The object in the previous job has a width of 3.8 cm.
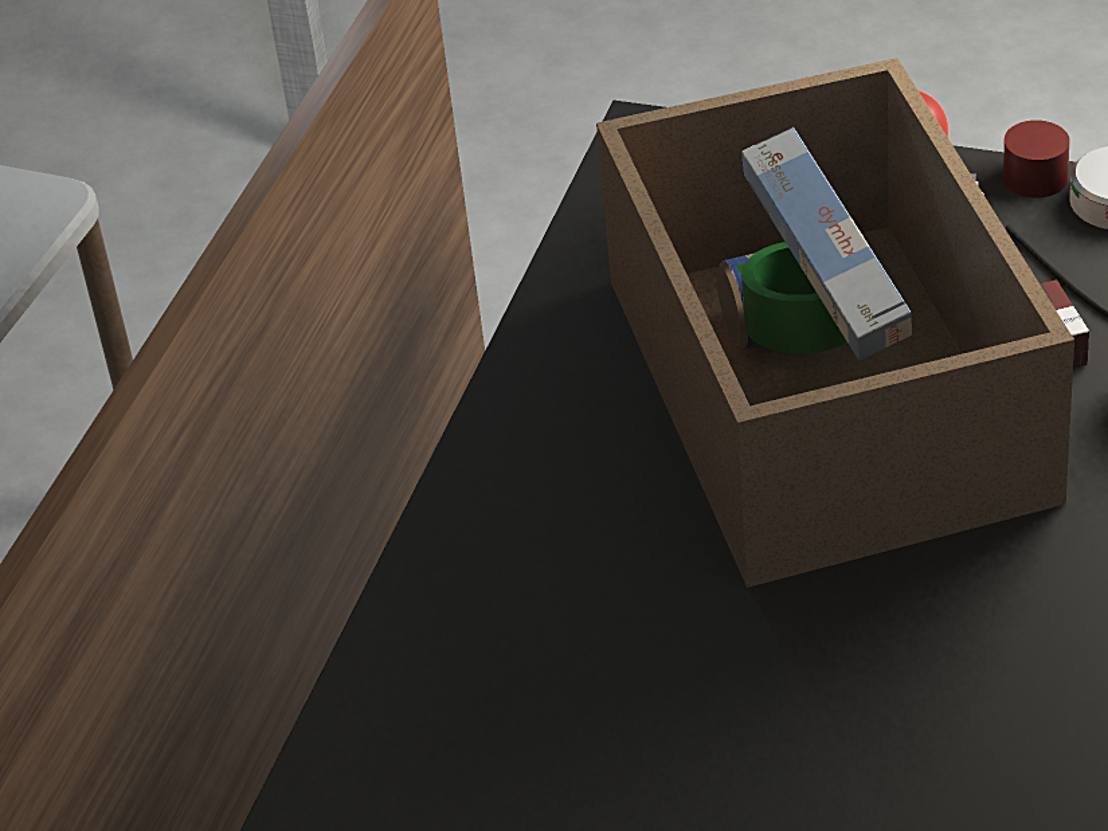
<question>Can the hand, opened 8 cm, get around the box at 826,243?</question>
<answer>Yes</answer>
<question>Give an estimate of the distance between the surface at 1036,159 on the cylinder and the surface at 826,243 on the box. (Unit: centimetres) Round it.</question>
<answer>Approx. 35 cm</answer>
